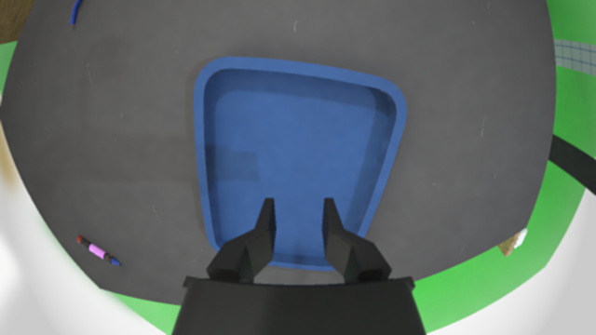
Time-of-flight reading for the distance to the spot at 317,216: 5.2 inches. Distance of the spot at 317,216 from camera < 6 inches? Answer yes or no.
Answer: Yes.
